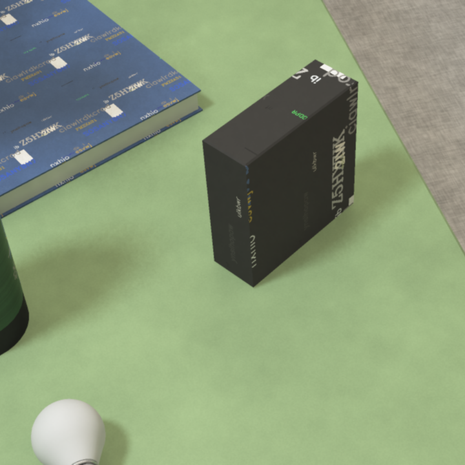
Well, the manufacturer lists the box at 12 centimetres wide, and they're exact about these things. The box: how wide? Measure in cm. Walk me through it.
Actual span ≈ 12.0 cm, as given
No estimate is needed, so the answer is 12.0 cm.
